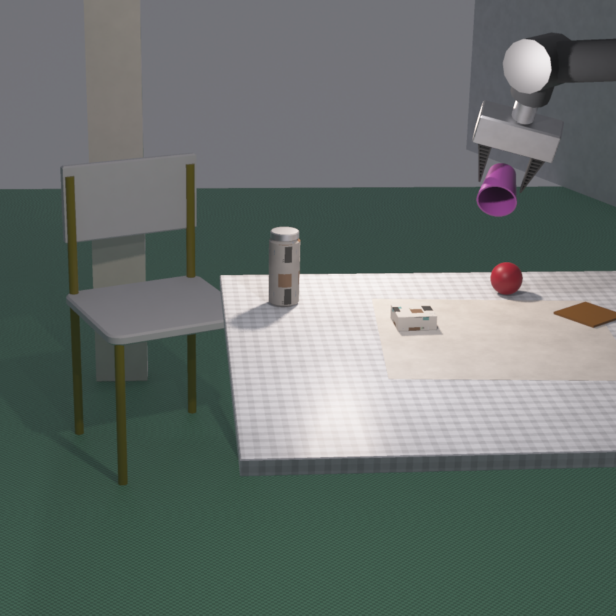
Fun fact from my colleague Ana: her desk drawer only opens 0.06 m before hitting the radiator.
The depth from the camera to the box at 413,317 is 2.69 m.
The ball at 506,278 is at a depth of 2.87 m.
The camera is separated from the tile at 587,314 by 2.79 m.
